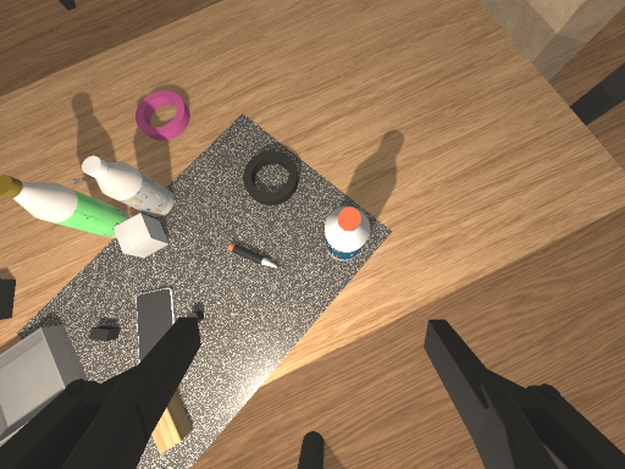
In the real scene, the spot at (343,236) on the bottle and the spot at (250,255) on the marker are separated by 8.4 in, point to point.
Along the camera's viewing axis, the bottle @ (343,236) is 14.7 in out.
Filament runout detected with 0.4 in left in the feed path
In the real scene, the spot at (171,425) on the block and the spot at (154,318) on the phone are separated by 7.1 in, point to point.
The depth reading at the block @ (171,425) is 16.8 in.
